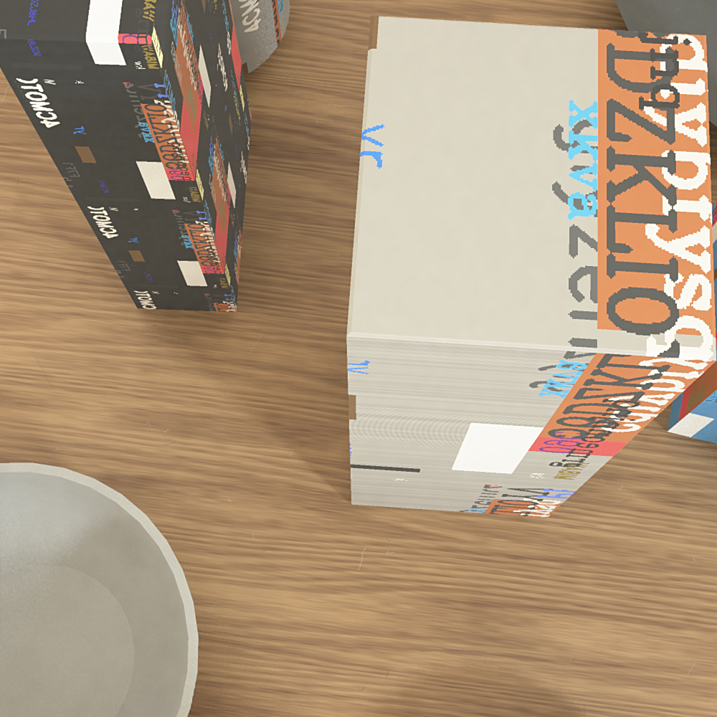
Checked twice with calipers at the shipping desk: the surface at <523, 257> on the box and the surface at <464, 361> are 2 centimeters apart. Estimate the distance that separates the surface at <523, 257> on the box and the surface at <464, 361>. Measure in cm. 2
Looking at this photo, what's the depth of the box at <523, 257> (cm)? 17.9
